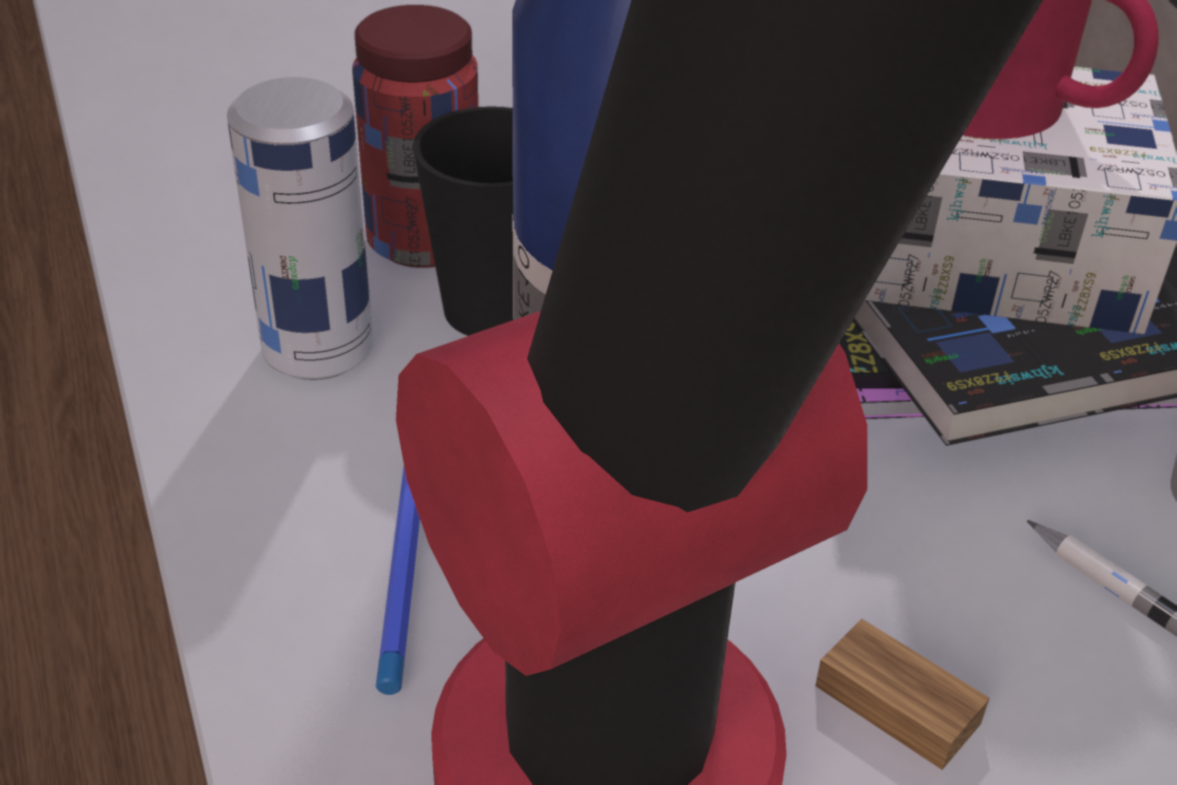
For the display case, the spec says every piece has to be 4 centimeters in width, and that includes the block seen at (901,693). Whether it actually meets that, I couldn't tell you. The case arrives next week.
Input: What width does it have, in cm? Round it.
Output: 3 centimeters
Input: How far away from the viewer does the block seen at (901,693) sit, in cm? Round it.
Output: 53 centimeters
